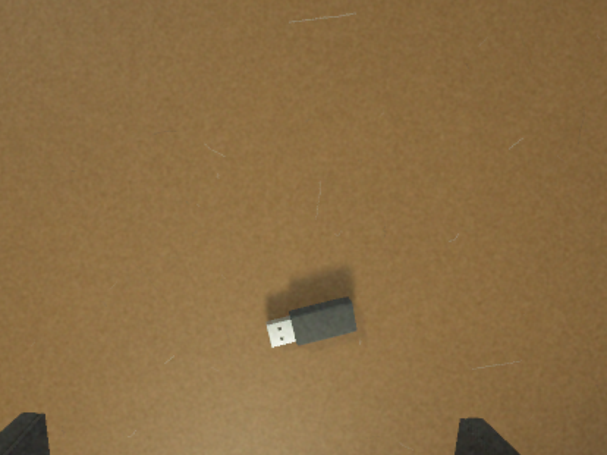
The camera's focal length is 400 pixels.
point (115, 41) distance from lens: 6 in
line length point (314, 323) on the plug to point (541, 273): 5 in
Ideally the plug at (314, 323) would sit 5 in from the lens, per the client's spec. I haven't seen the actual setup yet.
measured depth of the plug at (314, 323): 7 in
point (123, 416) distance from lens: 7 in
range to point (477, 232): 8 in
